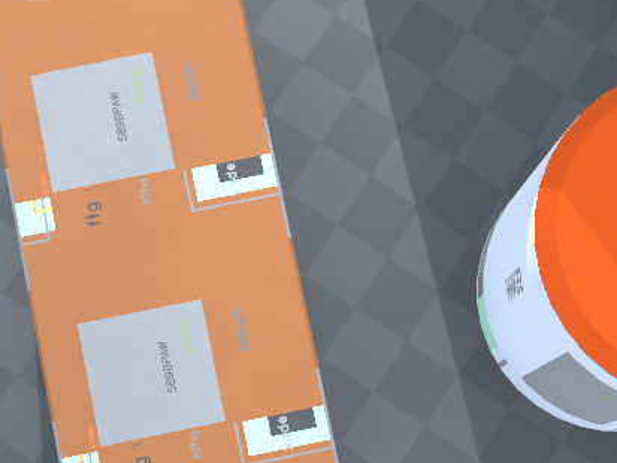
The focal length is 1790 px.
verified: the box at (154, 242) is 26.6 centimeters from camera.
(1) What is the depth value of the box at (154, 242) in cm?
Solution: 26.6
